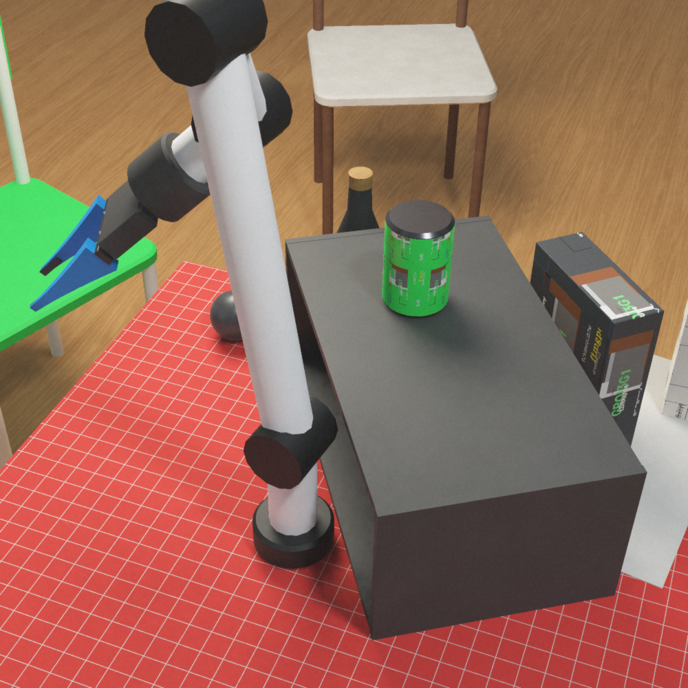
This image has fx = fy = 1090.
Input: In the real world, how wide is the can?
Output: 7.1 centimetres
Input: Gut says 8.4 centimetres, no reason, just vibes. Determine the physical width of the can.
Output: 7.1 centimetres
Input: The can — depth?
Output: 113.9 centimetres
